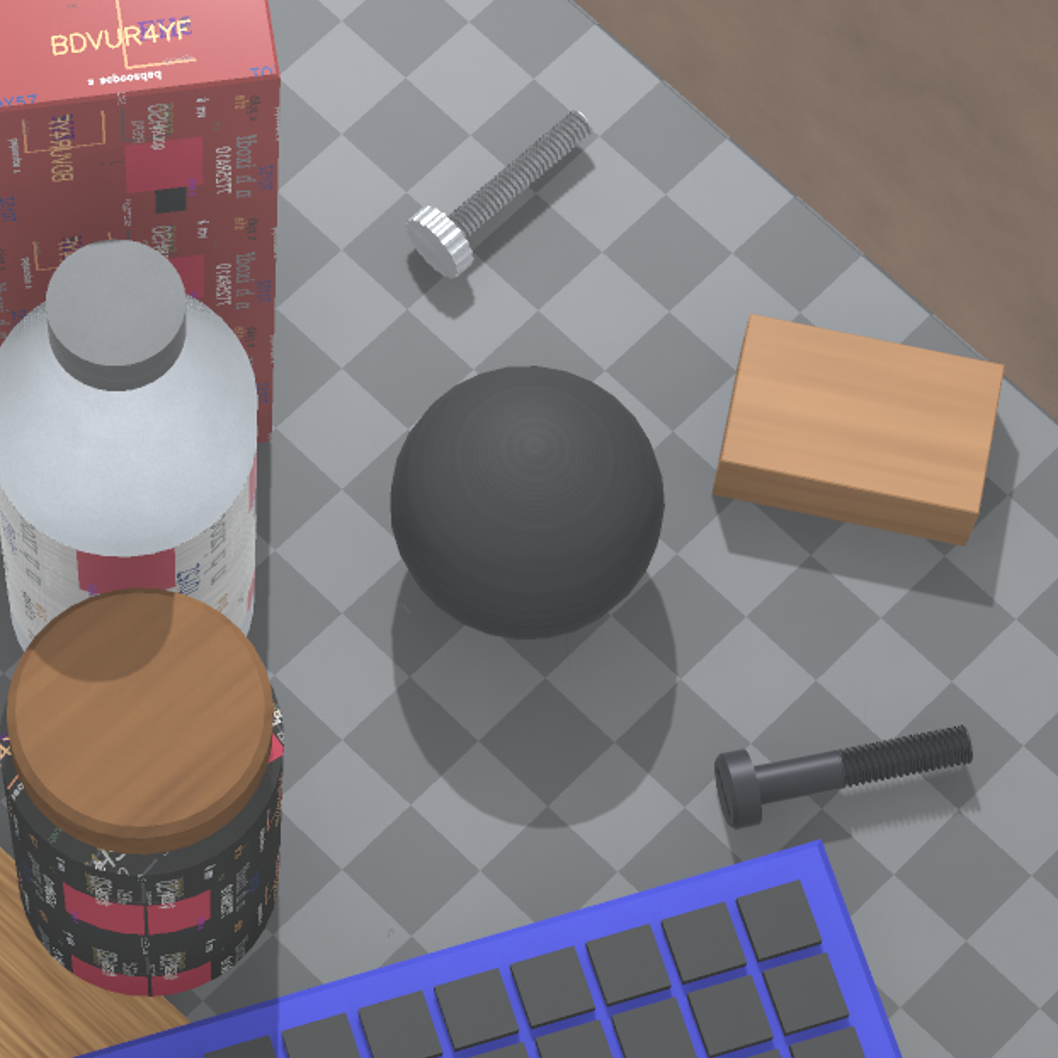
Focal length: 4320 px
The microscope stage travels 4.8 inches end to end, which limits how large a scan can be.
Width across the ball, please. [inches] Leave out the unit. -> 2.6
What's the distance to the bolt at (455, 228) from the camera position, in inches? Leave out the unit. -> 43.2
